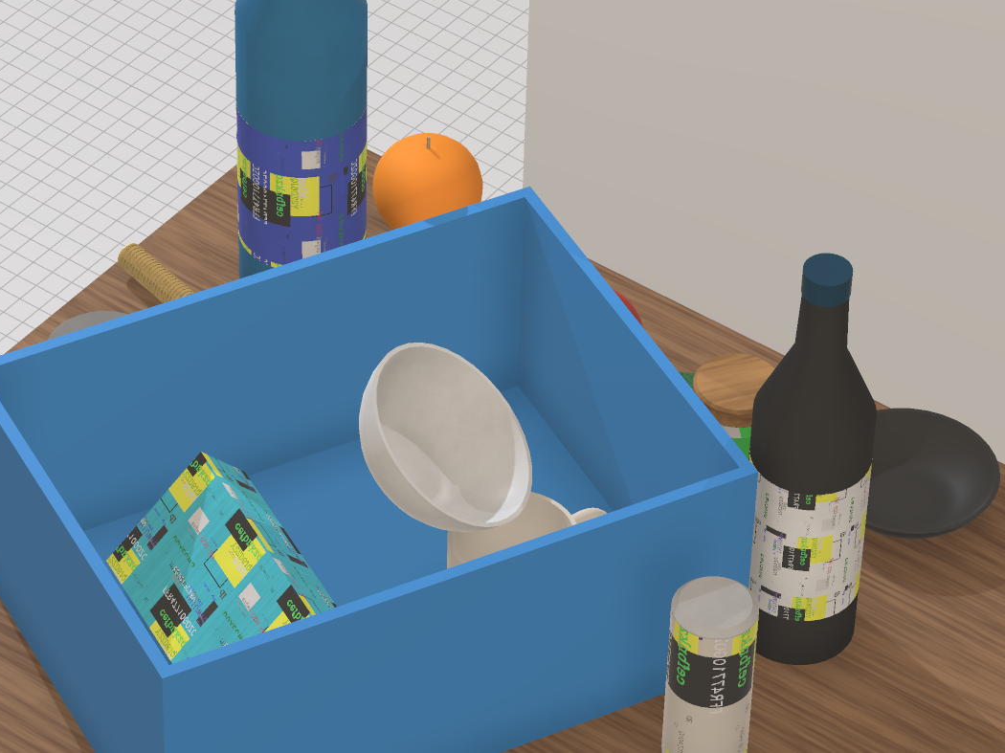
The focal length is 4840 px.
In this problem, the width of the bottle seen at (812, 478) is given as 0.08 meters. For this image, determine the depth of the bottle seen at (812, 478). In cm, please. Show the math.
Physical size = 8.0 cm (from the question)
Edges: (749, 452), (871, 465)
Size in pixels = sqrt((871 - 749)^2 + (465 - 452)^2) = 123 px
Depth = focal length * physical size / size in pixels = 4840 * 8.0 / 123 = 314.8 cm
